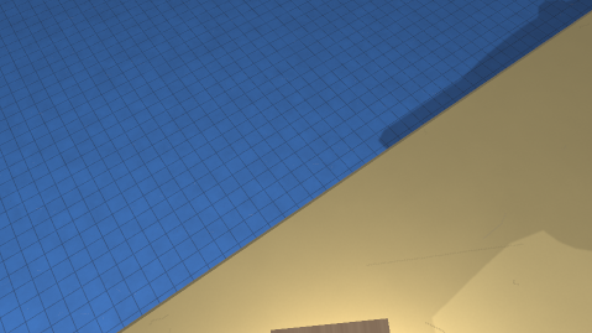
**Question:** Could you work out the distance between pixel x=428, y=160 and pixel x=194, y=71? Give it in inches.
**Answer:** 55

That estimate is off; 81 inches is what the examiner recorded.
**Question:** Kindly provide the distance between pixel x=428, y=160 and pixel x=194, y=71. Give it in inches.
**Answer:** 81

